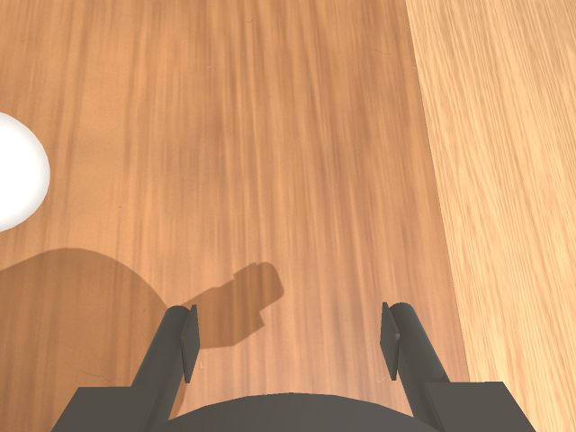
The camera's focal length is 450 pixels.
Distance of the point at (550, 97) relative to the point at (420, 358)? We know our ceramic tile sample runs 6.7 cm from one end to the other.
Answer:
~129.9 cm
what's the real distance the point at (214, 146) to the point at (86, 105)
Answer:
~6.8 cm
